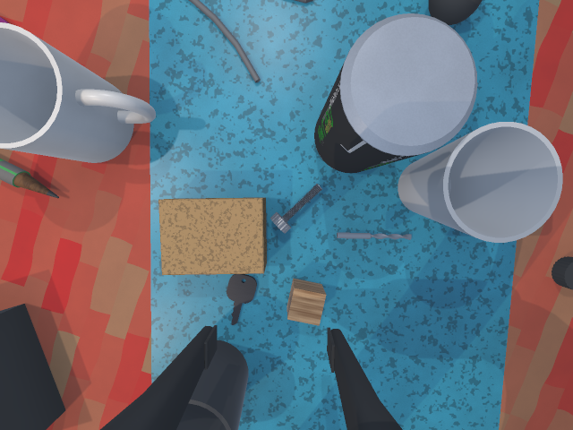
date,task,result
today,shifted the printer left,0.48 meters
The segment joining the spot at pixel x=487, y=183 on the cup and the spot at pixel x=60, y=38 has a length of 0.376 meters.
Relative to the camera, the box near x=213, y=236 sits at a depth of 0.217 meters.
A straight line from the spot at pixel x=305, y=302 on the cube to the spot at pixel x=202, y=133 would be 0.174 meters long.
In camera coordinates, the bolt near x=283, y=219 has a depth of 0.241 meters.
